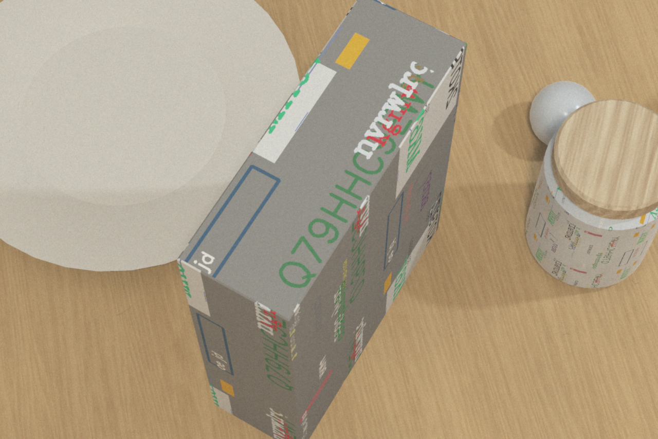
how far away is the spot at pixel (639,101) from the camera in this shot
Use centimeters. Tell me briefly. Roughly 89.4 cm.
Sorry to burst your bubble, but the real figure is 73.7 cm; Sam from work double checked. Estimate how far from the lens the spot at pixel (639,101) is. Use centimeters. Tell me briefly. That's 73.7 cm.
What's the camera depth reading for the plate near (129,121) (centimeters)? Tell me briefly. 72.9 cm from the camera.
